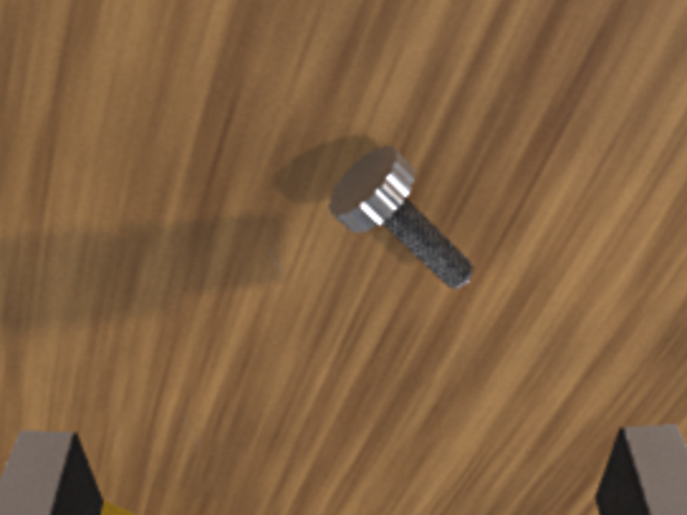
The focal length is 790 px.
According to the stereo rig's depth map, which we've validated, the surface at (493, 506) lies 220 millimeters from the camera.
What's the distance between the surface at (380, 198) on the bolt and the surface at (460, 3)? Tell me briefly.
38 millimeters
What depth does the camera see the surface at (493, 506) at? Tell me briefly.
According to the information above, 220 millimeters.
